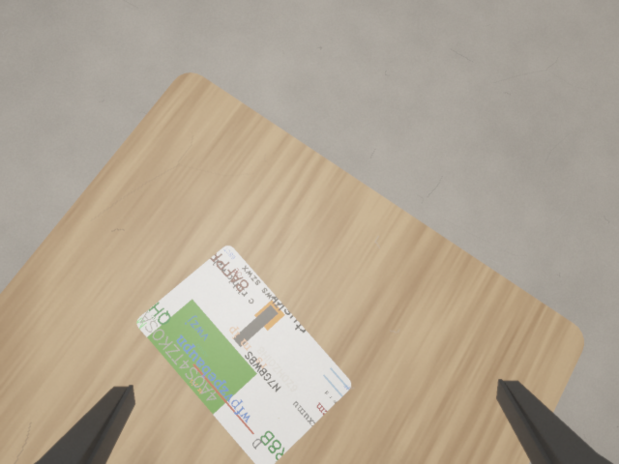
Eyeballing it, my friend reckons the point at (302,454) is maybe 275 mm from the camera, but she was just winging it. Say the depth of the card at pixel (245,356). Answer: approximately 244 mm
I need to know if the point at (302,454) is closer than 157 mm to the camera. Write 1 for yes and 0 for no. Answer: 0
